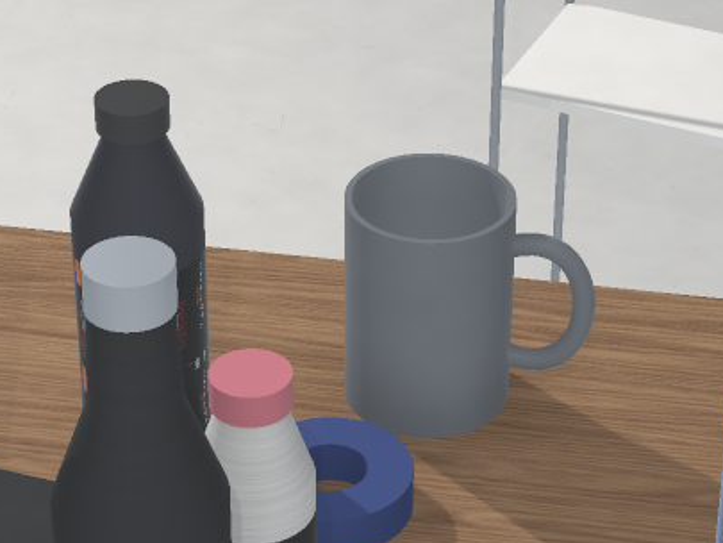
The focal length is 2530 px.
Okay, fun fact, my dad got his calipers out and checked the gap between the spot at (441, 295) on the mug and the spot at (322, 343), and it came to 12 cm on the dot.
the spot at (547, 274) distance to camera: 242.8 cm.
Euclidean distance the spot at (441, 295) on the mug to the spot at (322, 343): 12 cm.
